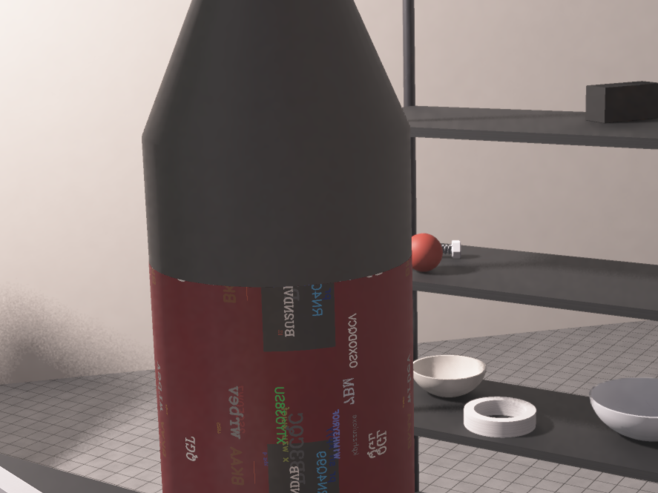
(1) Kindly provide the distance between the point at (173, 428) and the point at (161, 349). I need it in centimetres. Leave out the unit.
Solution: 2.3
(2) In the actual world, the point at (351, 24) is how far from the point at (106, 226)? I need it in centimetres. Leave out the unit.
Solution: 313.5
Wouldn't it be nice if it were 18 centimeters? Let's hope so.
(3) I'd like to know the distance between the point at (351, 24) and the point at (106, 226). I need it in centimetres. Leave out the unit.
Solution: 313.5
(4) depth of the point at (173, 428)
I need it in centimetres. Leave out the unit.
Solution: 34.1
